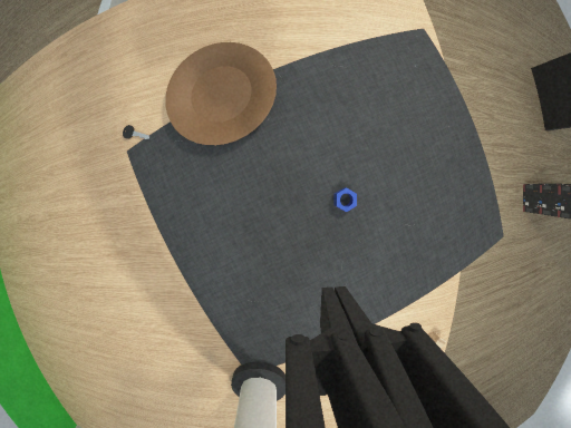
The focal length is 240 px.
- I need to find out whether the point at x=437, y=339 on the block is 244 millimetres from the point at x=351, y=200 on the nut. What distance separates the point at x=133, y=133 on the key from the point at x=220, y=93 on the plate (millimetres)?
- about 137 millimetres
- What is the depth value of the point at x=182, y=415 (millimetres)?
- about 349 millimetres
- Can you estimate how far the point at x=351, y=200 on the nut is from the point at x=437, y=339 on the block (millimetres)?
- about 284 millimetres
